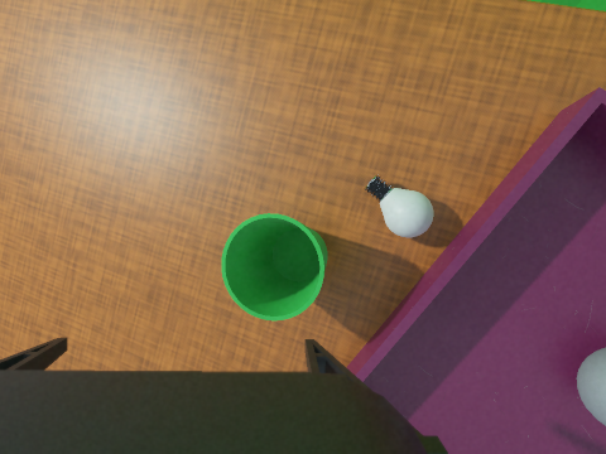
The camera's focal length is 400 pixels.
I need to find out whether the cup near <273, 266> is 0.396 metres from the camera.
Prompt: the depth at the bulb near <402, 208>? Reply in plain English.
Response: Depth: 0.298 metres.

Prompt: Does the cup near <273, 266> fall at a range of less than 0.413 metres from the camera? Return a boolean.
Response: true

